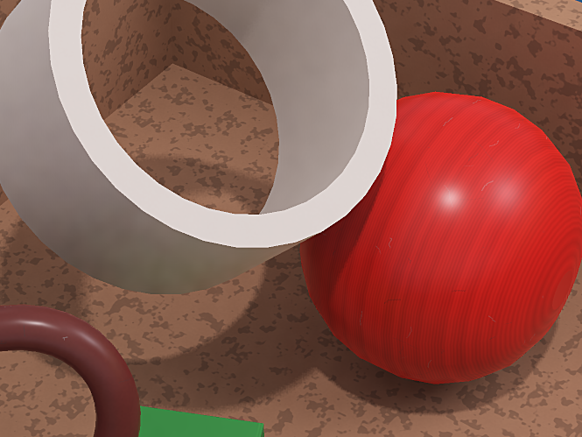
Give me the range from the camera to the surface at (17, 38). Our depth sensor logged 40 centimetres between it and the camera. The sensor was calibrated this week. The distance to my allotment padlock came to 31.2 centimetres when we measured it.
40 centimetres
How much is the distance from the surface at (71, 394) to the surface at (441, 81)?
approximately 14.5 centimetres
